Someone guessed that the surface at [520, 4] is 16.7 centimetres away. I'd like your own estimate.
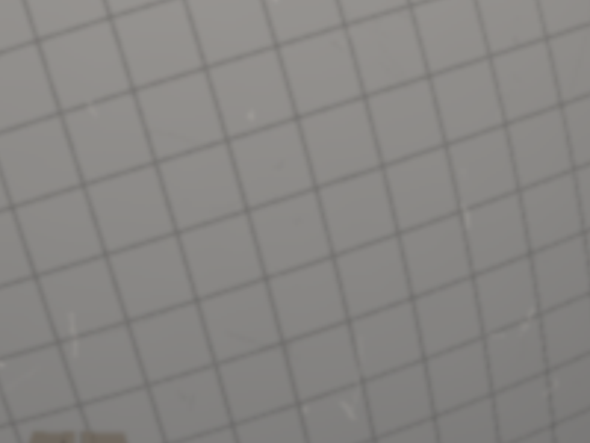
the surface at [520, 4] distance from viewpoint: 21.4 centimetres
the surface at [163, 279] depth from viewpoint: 20.6 centimetres
